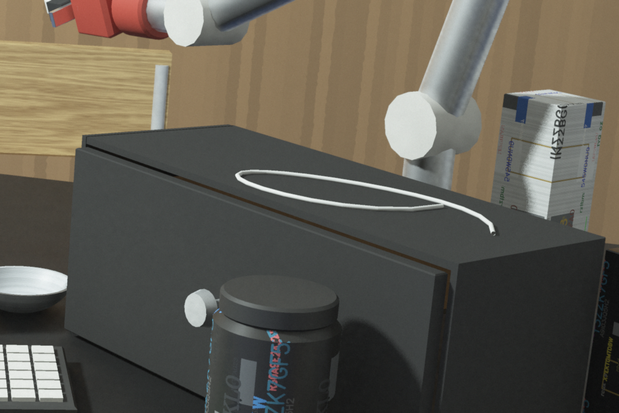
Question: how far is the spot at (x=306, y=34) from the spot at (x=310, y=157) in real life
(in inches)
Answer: Approximately 125 inches.

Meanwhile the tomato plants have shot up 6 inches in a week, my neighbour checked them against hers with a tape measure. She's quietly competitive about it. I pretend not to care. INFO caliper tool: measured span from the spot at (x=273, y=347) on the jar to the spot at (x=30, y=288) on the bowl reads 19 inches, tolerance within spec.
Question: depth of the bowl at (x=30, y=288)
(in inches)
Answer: It's 56 inches away.

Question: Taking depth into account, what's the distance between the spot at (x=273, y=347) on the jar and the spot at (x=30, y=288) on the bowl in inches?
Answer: Based on your figure, 19 inches.

